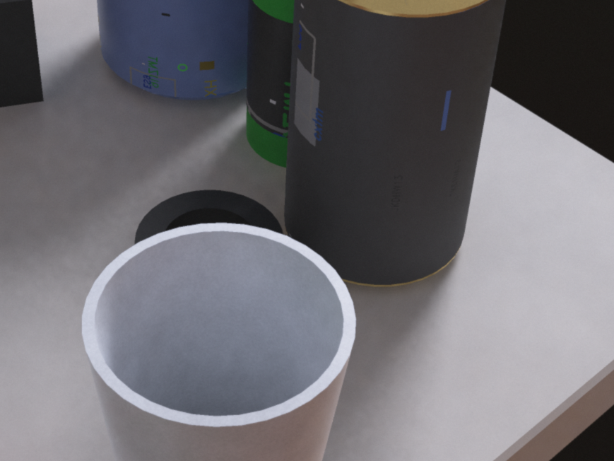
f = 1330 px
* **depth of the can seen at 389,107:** 408 mm
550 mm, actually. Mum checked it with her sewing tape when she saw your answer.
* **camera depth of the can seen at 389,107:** 550 mm
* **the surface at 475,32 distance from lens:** 536 mm
